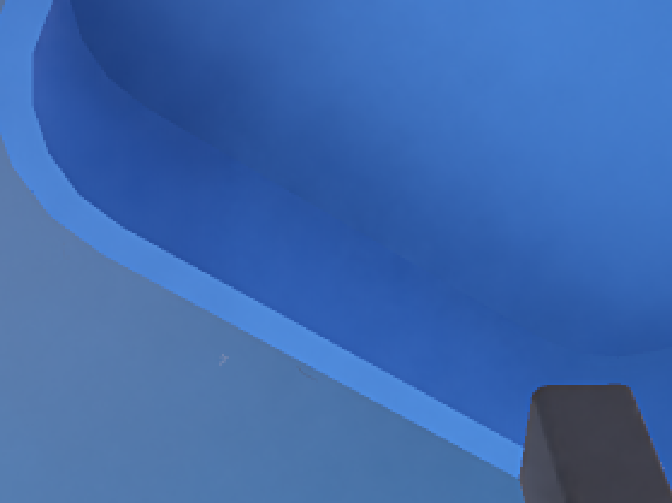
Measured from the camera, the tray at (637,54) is 256mm away.
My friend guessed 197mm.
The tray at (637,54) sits 256mm from the camera.
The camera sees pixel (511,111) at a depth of 262mm.
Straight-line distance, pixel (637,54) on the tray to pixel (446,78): 36mm.
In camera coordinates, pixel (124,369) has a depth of 295mm.
